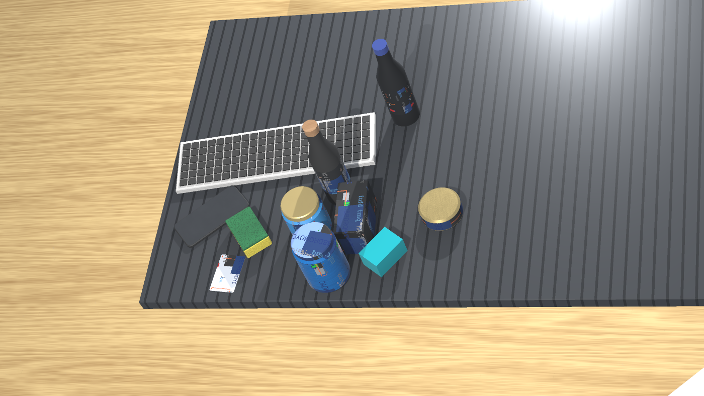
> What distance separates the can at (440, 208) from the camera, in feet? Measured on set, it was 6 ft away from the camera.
6 ft
